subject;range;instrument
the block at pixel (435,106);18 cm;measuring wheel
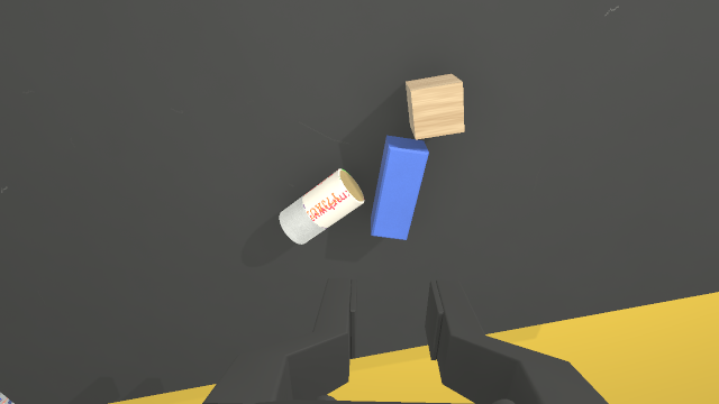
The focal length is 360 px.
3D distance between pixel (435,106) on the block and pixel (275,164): 10.4 cm
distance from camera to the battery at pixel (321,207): 21 cm
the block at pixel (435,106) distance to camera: 18 cm
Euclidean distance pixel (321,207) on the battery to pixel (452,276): 11.9 cm
